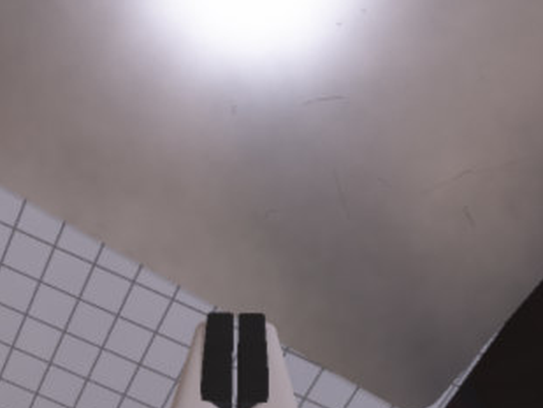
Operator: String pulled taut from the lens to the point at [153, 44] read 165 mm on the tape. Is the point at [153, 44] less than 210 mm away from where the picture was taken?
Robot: Yes.
